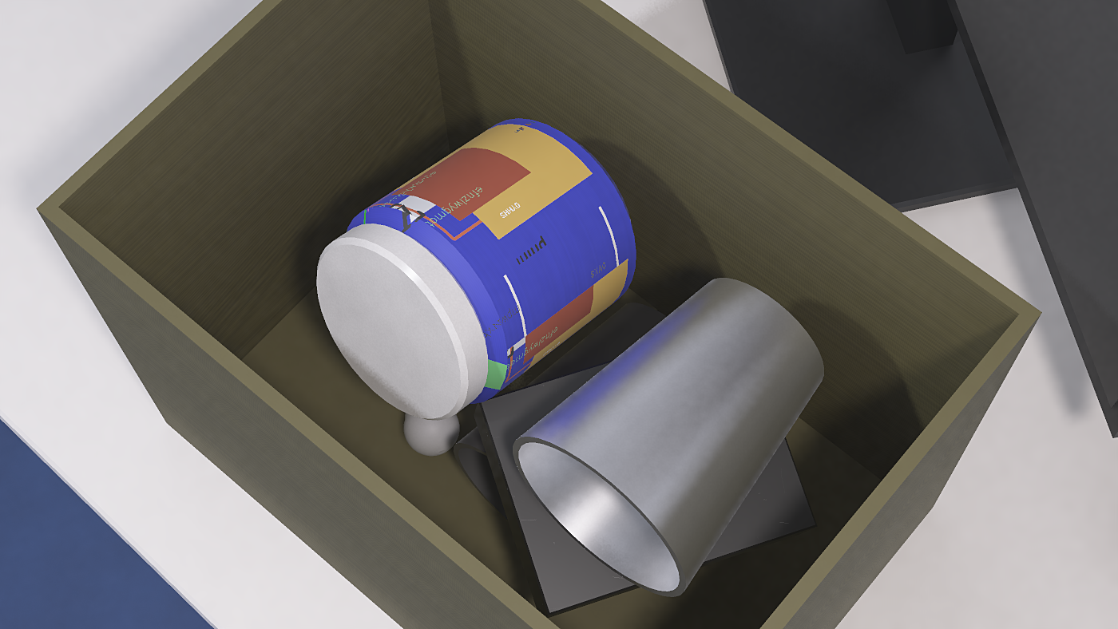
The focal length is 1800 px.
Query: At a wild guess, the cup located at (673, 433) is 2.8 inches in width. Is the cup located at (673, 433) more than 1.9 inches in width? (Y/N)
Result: Y
